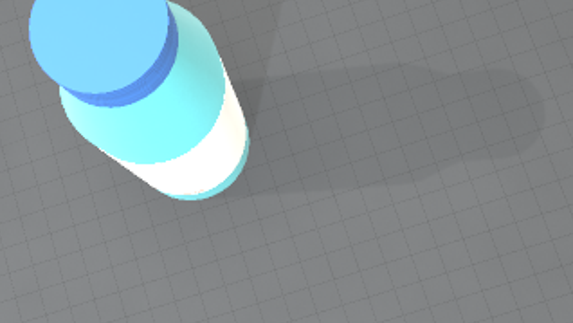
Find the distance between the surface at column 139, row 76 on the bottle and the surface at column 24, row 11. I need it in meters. 0.165 m
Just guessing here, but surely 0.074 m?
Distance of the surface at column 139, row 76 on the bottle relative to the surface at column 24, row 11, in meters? 0.165 m
